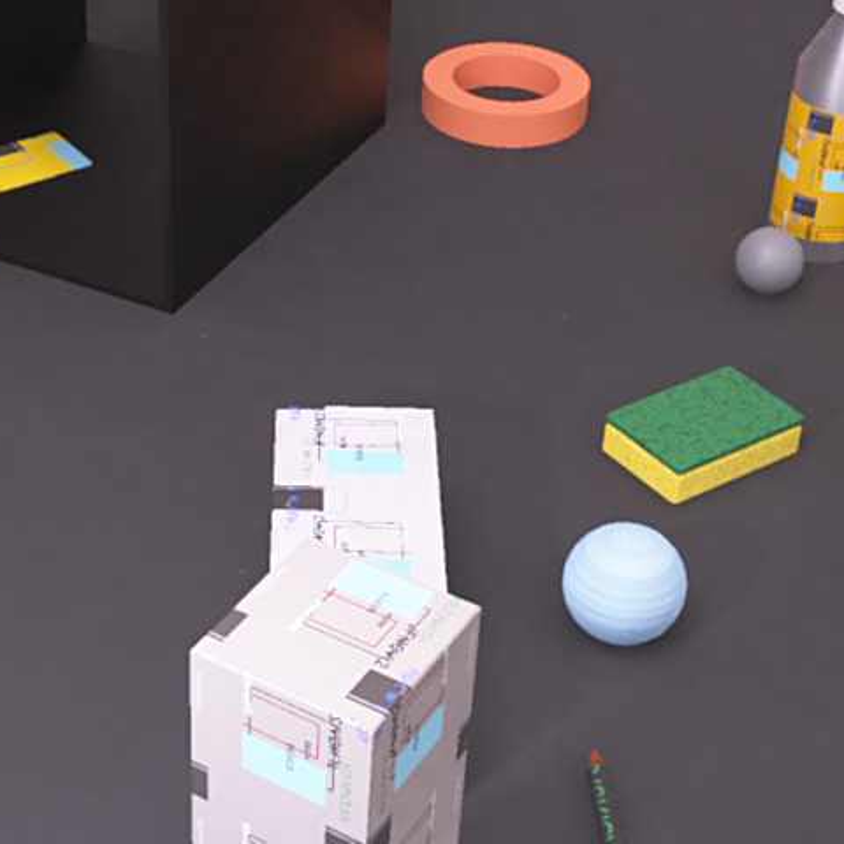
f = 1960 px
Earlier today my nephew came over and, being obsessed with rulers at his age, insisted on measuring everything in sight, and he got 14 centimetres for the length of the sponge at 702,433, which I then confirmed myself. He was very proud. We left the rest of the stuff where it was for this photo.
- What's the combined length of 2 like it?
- Going by the figure you gave, it's 28 centimetres.
